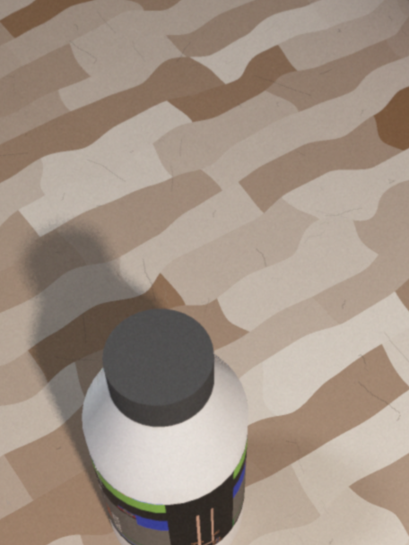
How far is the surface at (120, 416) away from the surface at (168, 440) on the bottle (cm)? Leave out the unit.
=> 1.5
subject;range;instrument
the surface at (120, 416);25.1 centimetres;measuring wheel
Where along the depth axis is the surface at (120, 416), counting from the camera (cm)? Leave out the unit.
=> 25.1
